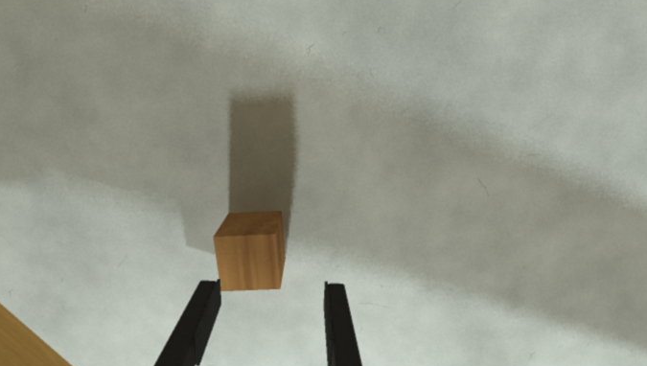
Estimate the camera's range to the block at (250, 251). Approximately 15.7 cm.
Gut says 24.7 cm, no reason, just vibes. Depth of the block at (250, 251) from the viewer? Approximately 15.7 cm.
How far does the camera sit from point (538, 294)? Approximately 20.1 cm.
